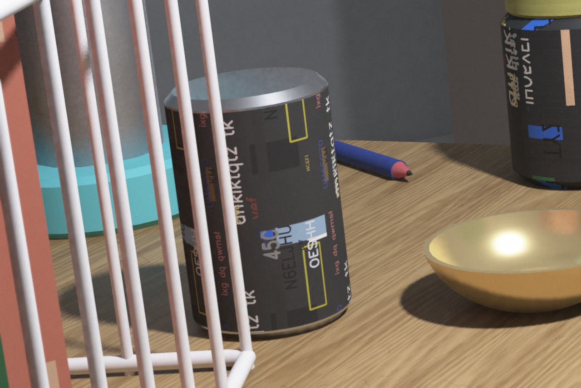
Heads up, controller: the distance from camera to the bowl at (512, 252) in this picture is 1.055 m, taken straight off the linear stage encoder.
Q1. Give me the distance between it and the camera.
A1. 1.055 m

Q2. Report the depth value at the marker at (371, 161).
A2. 1.33 m

